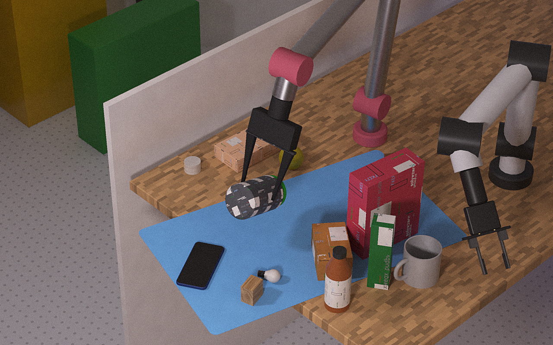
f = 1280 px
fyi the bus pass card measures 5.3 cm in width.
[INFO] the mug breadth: 9 cm
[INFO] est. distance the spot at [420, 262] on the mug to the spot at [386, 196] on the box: 17 cm
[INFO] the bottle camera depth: 274 cm
